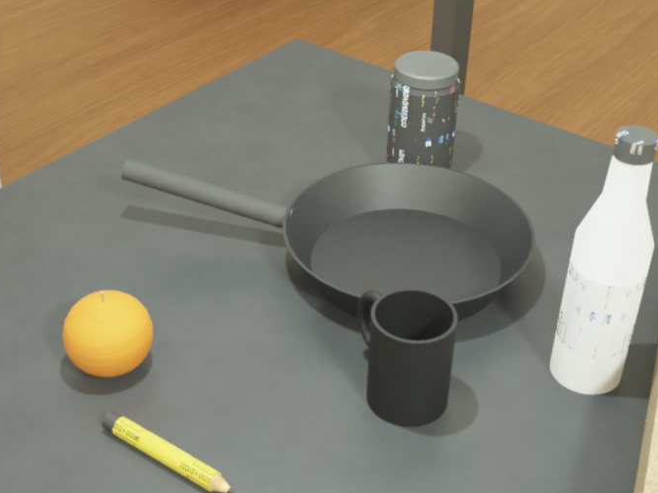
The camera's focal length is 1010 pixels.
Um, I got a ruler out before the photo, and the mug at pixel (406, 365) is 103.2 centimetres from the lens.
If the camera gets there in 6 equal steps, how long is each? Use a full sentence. It works out to 17.2 centimetres.
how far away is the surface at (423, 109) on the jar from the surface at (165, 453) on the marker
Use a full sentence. The 3D distance between the surface at (165, 453) on the marker and the surface at (423, 109) on the jar comes to 61.3 centimetres.
